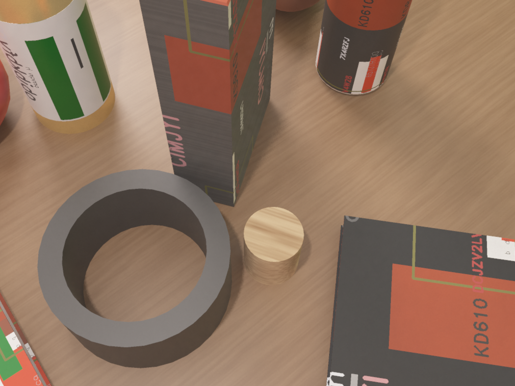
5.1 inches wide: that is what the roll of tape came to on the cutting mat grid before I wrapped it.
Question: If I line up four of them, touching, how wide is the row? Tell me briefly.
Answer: Going by the figure you gave, it's 20.4 inches.

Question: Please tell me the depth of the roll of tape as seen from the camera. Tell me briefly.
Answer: 18.2 inches from the camera.

